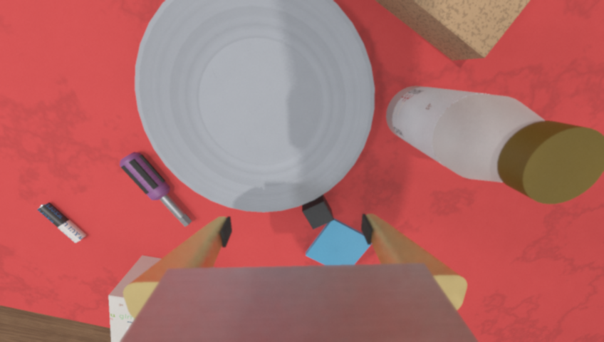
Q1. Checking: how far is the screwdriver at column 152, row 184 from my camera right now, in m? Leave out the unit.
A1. 0.215

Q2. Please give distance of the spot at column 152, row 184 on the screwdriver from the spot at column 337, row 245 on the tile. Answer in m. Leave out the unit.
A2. 0.182

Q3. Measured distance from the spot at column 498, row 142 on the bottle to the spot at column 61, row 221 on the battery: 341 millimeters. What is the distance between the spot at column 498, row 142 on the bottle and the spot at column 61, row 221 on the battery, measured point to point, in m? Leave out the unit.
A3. 0.341

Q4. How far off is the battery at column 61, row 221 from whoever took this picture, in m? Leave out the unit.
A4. 0.238

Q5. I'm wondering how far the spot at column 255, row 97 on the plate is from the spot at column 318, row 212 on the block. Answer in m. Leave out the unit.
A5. 0.111

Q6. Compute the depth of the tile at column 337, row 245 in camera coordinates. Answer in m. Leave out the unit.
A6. 0.258

